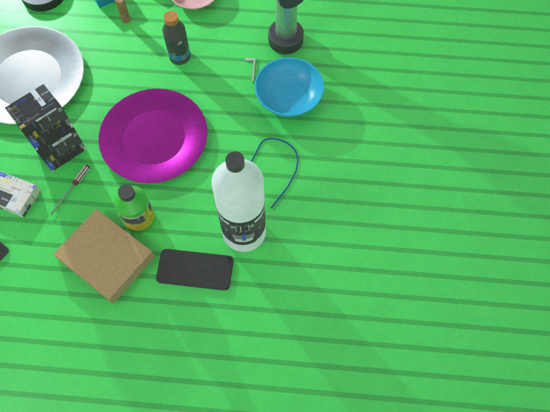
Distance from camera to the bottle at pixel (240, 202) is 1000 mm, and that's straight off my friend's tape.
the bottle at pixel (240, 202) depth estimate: 1000 mm.
